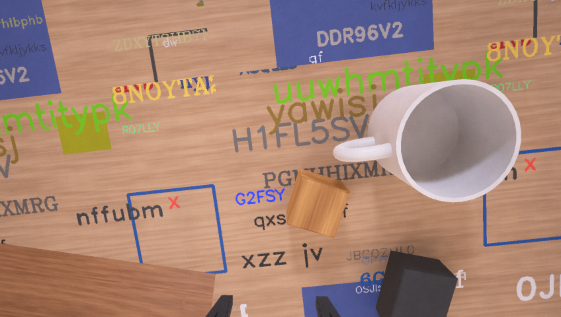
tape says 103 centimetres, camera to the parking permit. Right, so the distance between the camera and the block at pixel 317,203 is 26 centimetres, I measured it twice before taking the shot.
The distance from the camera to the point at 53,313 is 32 centimetres.
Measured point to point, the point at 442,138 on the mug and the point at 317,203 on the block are 12 centimetres apart.
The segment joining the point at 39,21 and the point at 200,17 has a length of 13 centimetres.
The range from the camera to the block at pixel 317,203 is 26 centimetres.
